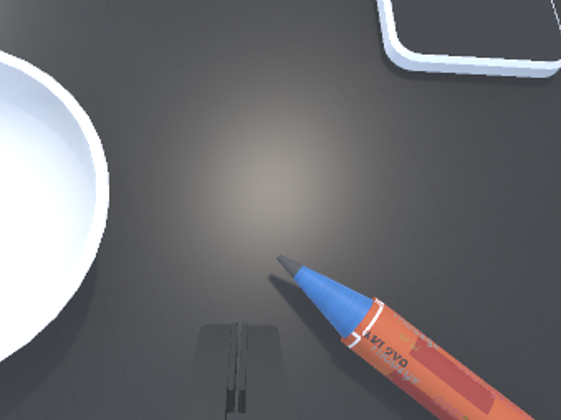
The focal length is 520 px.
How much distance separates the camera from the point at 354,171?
Looks like 16.8 cm.
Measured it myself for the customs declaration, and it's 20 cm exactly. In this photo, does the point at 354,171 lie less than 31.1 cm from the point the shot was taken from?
yes
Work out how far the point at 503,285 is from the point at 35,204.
It comes to 16.6 cm.
